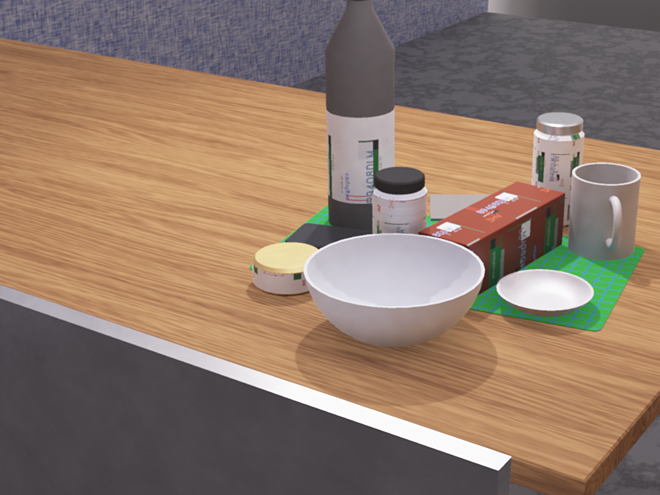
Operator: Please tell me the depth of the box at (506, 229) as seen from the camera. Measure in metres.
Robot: around 1.36 m
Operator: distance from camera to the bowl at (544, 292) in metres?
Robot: around 1.34 m
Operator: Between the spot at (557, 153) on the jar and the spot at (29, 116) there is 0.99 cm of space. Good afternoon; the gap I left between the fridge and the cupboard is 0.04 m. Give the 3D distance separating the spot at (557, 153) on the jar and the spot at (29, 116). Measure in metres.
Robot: It looks closer to 0.99 m, so I'd double-check that 0.99 cm.
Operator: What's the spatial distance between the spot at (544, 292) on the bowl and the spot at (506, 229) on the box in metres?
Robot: around 0.09 m
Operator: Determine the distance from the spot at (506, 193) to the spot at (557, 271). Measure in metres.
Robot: around 0.14 m
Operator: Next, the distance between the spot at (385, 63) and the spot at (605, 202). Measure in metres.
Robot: around 0.32 m
